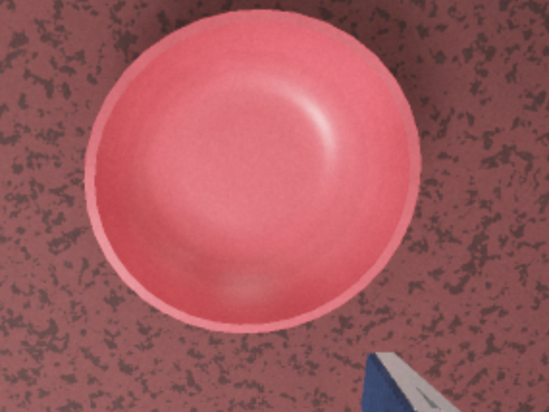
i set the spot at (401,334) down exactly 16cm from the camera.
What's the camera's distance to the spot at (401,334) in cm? The depth is 16cm.
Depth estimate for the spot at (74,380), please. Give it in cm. The camera is 14.9cm from the spot at (74,380).
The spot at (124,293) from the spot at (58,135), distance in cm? I get 4.4cm.
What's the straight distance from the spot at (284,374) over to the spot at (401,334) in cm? 3.2cm
